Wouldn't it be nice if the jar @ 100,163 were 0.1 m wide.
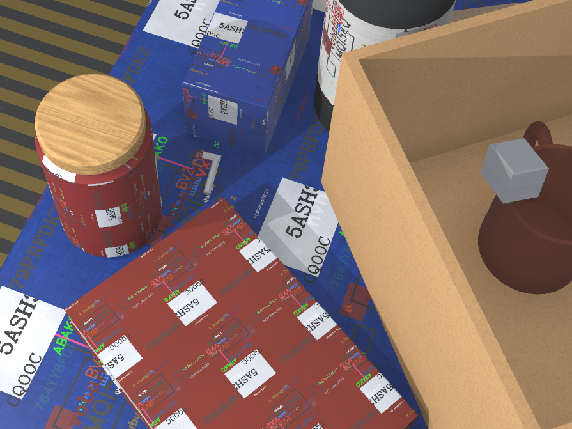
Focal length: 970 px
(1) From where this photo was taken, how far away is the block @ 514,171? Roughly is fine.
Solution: 0.62 m.
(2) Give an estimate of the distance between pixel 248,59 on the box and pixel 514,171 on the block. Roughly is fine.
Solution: 0.22 m.
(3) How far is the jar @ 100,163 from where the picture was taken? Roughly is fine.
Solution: 0.61 m.
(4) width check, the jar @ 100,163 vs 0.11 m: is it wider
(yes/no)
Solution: No.
